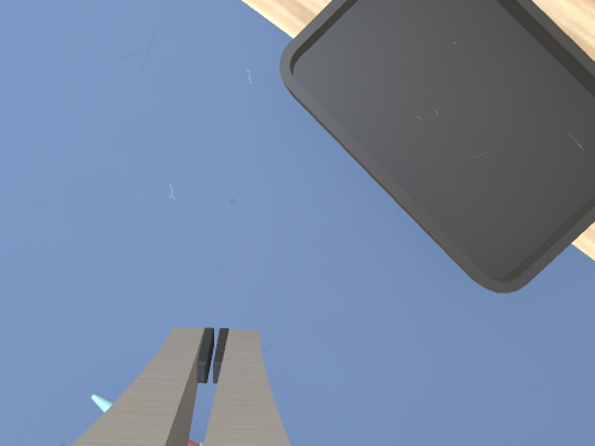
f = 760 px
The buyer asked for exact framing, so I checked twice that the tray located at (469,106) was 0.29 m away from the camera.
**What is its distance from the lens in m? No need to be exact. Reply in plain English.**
Seen from the camera, the tray located at (469,106) lies at a depth of 0.29 m.

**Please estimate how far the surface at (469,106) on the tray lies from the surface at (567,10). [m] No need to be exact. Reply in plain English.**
Between the surface at (469,106) on the tray and the surface at (567,10), the distance is 0.05 m.

